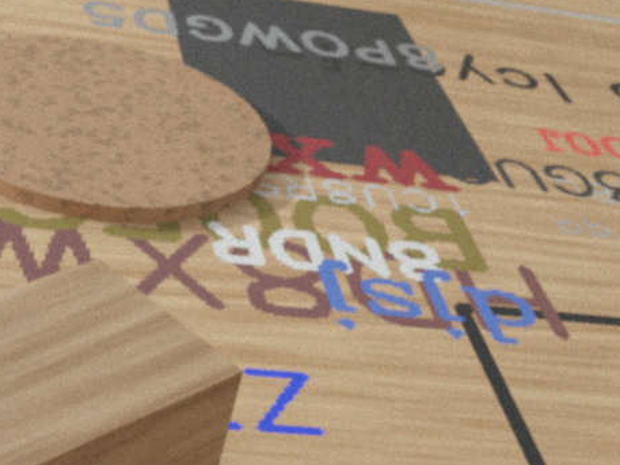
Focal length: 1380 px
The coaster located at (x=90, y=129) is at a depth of 321mm.
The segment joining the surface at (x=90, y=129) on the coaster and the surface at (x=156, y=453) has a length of 150mm.
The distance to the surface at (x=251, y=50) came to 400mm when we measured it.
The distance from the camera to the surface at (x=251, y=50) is 400mm.
